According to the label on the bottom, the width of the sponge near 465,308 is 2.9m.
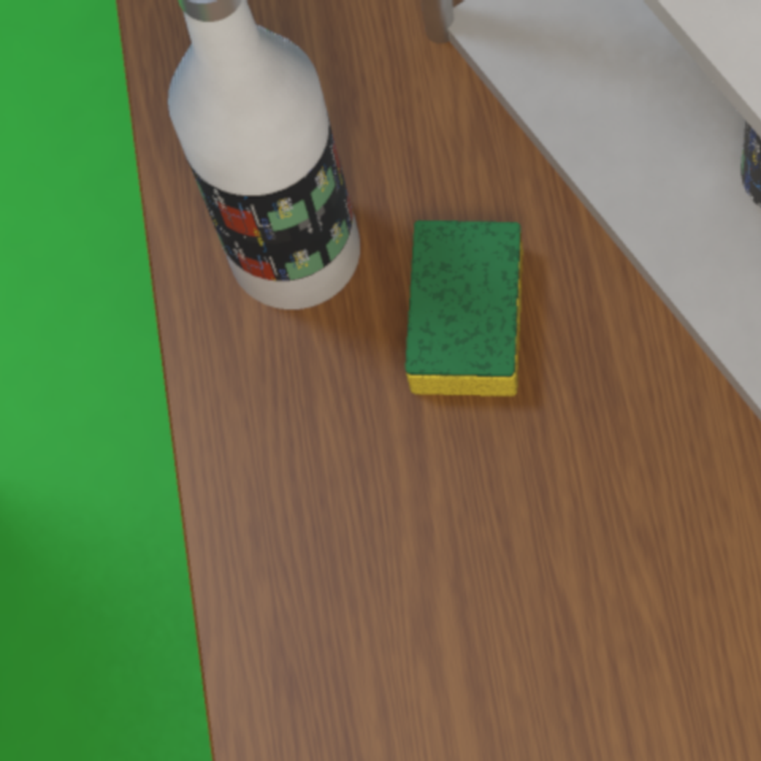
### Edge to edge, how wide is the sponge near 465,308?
That 2.9m doesn't fit this picture. I'd estimate 0.061m.

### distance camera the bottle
Approximately 1.104m

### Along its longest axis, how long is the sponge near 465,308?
Approximately 0.098m

